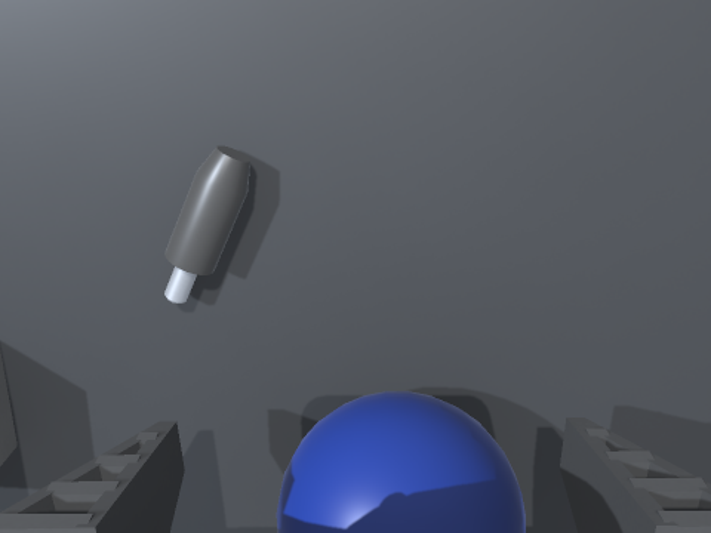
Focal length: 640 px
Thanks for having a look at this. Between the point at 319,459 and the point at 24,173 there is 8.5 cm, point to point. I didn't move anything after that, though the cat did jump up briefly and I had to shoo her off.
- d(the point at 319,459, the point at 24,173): 8.5 cm
